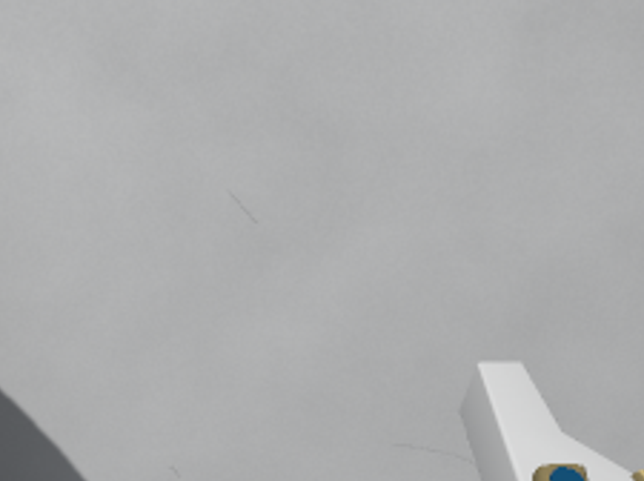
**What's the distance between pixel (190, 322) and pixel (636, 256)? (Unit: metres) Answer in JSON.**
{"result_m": 0.086}

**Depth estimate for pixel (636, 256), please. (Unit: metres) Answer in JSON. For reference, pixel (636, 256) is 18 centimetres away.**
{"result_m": 0.18}

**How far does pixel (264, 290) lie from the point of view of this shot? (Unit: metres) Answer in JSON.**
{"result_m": 0.17}

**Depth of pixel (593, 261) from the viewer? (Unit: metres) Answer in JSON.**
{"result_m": 0.179}

